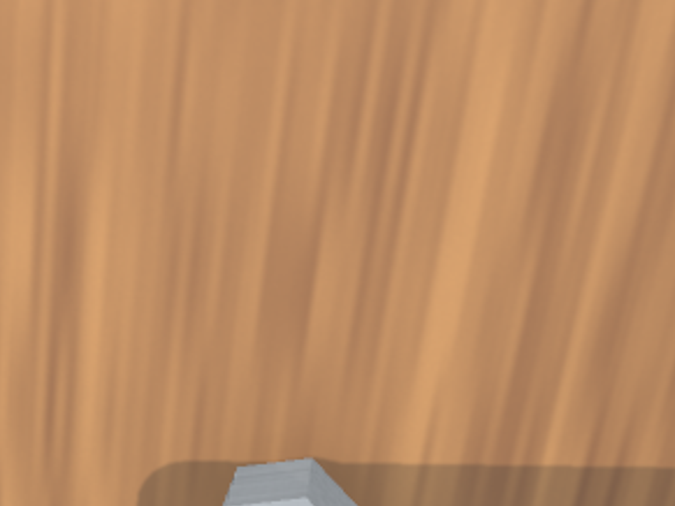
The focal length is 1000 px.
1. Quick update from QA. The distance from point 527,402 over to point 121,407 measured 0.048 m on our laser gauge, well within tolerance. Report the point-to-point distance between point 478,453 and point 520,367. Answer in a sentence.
The distance from point 478,453 to point 520,367 is 0.012 m.
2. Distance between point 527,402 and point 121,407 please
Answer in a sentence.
Point 527,402 and point 121,407 are 0.048 m apart.
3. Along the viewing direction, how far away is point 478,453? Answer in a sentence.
Measured from the camera, point 478,453 is 0.12 m away.
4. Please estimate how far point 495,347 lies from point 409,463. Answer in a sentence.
Measured in 3D, the distance from point 495,347 to point 409,463 is 0.018 m.
